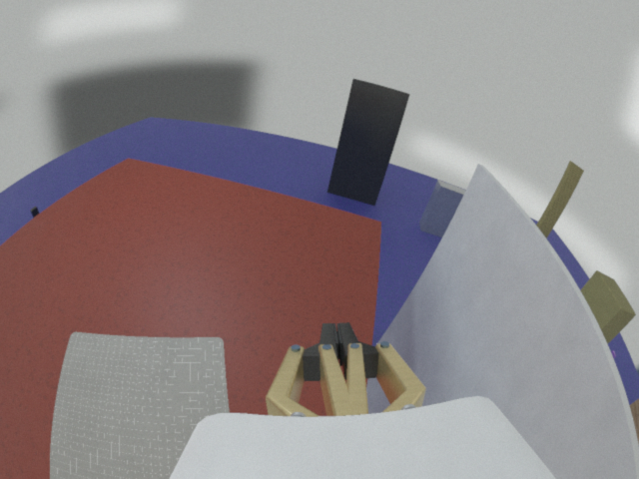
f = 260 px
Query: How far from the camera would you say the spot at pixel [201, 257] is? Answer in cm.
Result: 56.1 centimeters
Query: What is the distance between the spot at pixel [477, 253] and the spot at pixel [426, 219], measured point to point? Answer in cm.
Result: 206.3 centimeters
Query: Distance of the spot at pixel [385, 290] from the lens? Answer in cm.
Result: 181.3 centimeters
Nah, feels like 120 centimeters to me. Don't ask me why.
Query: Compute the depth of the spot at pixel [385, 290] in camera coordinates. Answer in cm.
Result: 181.3 centimeters
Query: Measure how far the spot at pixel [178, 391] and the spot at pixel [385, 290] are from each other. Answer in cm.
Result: 165.2 centimeters
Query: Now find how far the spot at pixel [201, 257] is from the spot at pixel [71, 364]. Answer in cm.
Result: 37.6 centimeters
